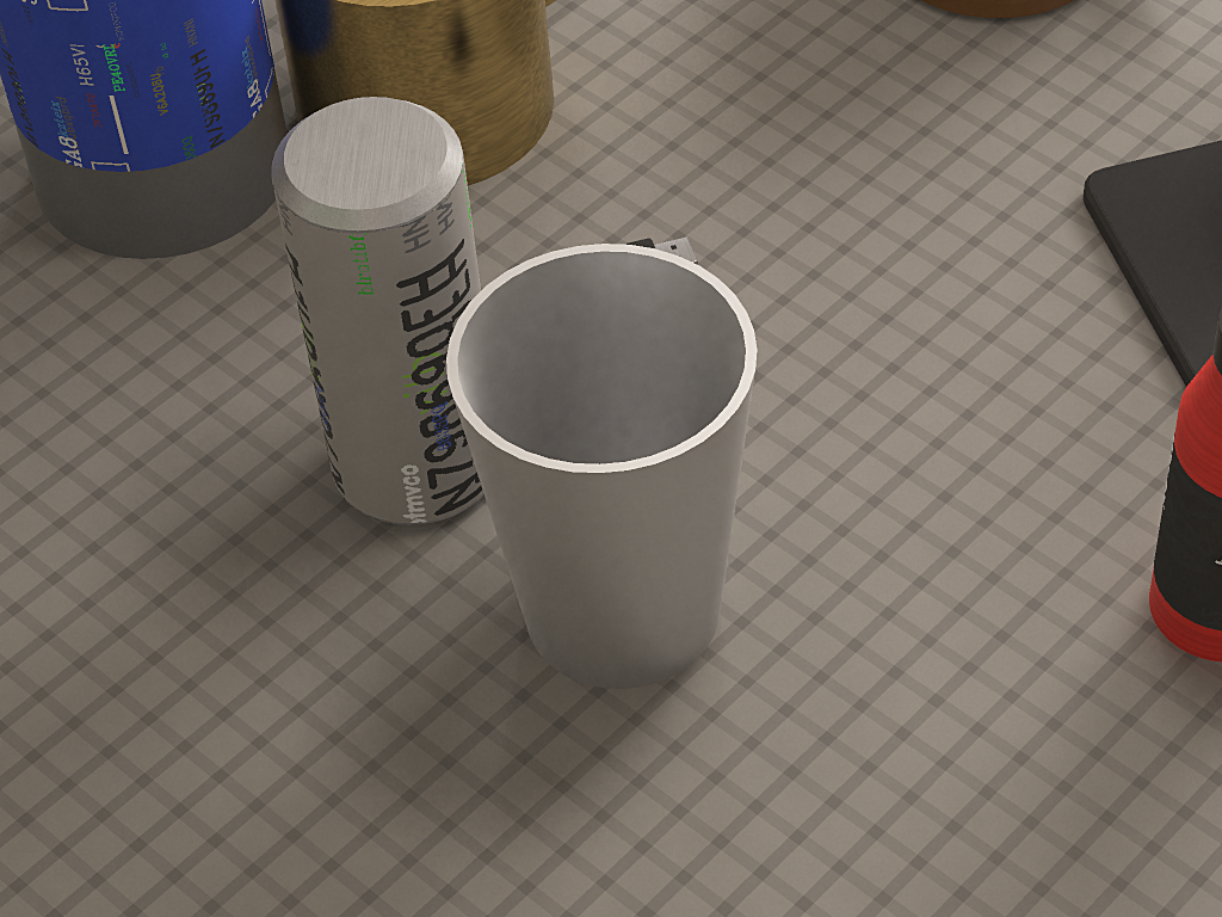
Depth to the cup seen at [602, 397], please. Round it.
80 cm from the camera.
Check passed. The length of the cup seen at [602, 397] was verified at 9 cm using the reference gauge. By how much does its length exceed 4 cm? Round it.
That would be 5 cm.
